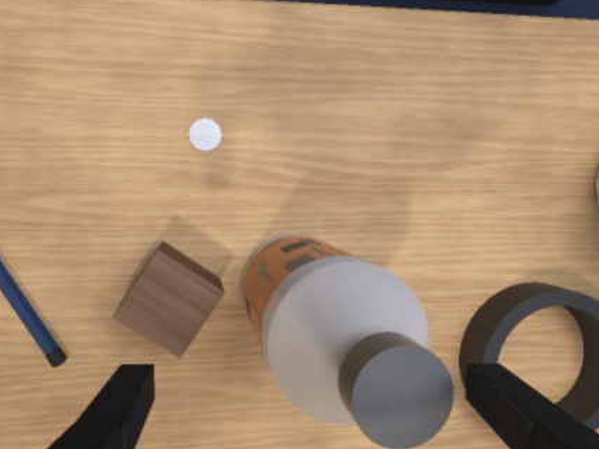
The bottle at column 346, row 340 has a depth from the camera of 15.7 cm.
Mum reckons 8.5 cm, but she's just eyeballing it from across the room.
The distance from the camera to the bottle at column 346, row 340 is 15.7 cm.
